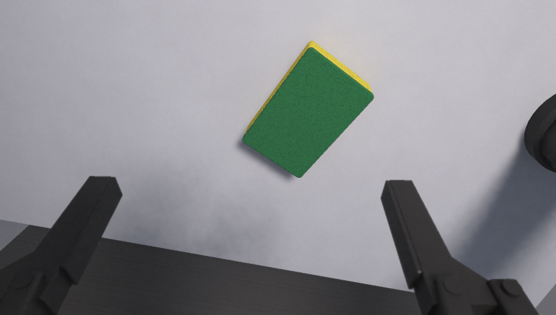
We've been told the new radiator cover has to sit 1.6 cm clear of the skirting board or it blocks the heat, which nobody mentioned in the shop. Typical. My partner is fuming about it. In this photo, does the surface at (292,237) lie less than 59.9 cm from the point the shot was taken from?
yes

